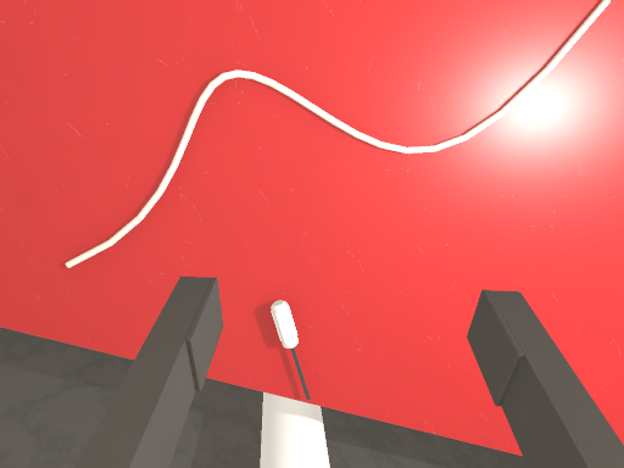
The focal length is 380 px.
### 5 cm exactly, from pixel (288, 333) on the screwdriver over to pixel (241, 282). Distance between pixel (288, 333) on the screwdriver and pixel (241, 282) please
5 cm, as you mentioned.

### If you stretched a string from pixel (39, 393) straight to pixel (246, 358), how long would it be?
I get 30 cm.

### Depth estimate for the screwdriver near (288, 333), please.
It's 27.6 cm away.

